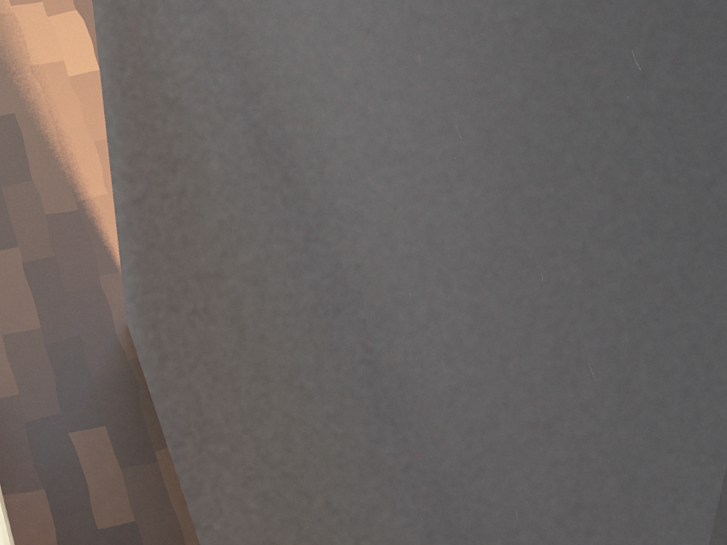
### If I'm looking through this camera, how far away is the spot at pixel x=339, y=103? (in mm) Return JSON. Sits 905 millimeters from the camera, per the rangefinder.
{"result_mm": 905}

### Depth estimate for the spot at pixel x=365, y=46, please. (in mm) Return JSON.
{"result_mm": 837}

